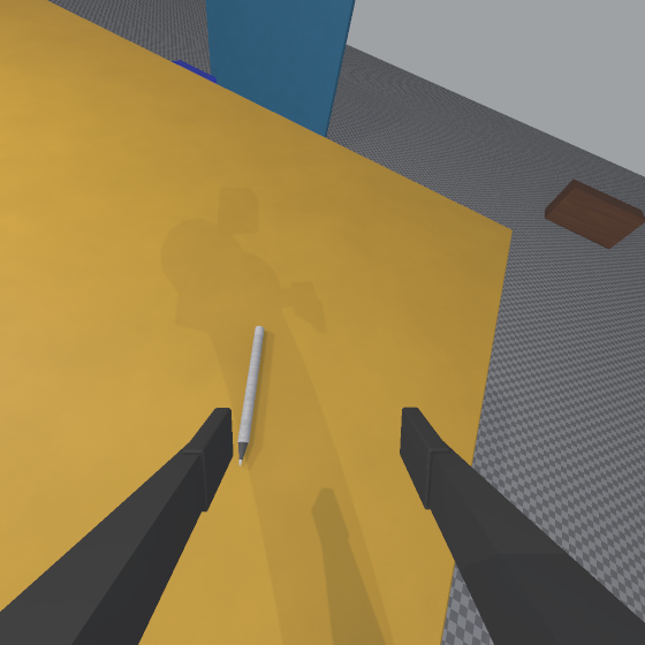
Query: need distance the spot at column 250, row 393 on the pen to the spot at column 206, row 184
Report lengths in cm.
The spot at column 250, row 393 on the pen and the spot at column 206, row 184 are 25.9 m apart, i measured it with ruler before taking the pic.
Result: 25.9 m can't be right. It looks like about 25.9 centimeters.
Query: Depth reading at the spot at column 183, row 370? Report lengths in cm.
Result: 20.8 centimeters
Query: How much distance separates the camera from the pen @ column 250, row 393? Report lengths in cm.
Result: 20.2 centimeters
